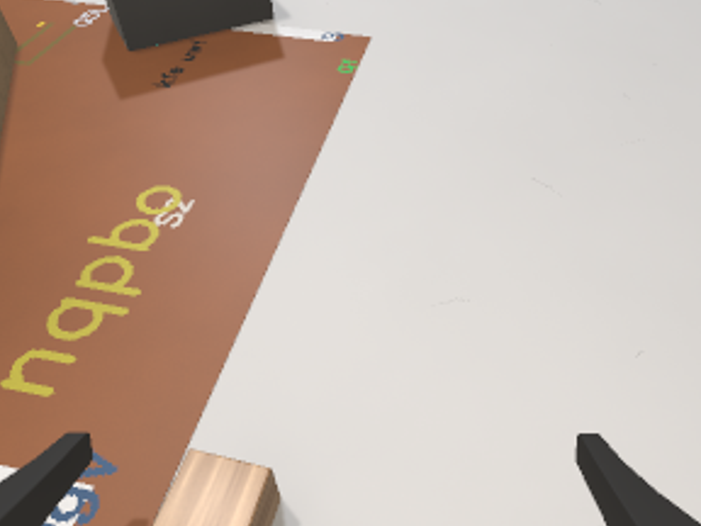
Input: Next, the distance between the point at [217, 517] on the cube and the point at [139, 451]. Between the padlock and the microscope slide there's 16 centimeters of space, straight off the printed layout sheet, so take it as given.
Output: about 4 centimeters
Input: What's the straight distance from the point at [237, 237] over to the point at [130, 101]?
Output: about 10 centimeters
